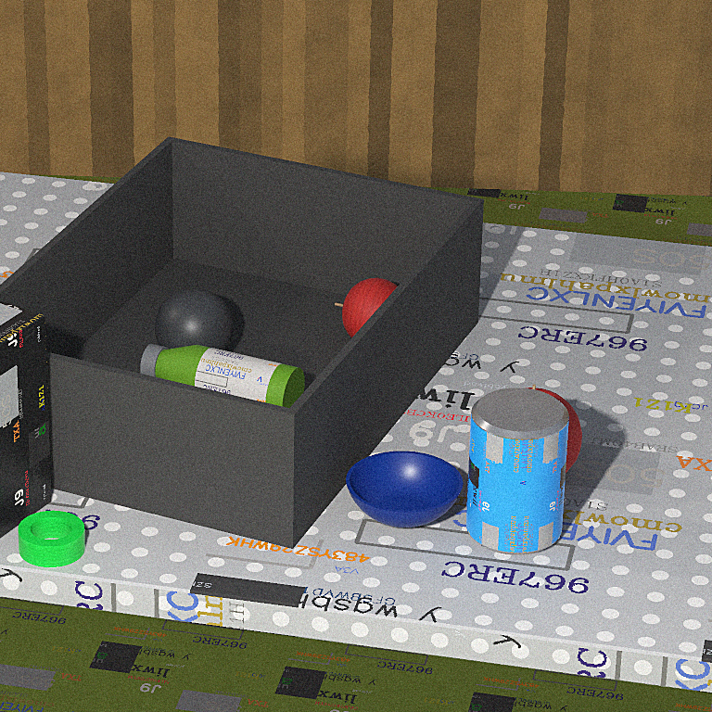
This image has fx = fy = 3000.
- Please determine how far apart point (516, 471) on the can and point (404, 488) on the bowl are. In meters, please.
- 0.14 metres
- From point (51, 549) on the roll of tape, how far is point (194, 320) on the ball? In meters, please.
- 0.31 metres
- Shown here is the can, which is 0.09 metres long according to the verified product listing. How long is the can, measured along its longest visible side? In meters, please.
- 0.09 metres
